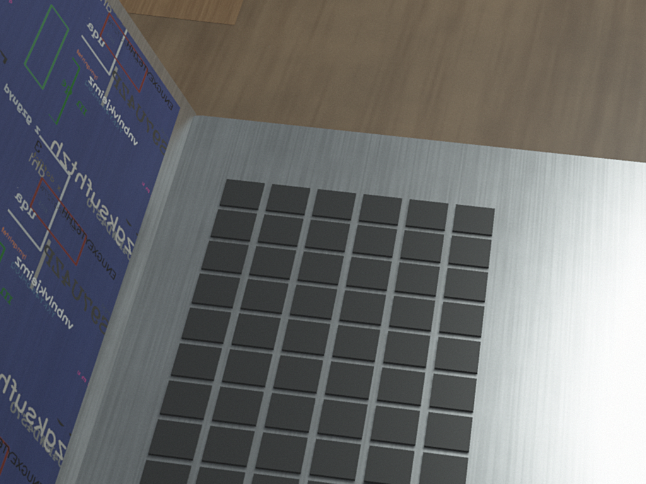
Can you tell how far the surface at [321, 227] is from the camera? About 684mm
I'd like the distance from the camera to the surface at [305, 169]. About 712mm
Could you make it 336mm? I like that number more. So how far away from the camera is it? About 712mm
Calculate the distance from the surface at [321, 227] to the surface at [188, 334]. About 78mm
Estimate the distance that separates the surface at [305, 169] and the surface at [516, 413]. About 155mm
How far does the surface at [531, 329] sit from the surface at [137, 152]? About 172mm
